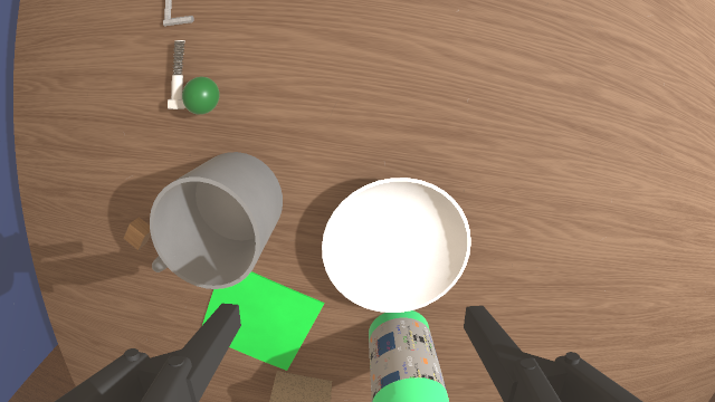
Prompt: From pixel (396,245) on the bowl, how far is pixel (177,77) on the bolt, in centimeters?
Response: 23.9

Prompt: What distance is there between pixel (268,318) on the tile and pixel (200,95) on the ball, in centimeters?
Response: 22.4

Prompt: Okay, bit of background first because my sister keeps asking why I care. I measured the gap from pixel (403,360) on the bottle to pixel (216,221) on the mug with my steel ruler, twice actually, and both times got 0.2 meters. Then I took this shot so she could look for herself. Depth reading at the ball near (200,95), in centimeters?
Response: 24.9

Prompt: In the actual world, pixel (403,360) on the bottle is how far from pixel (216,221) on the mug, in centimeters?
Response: 20

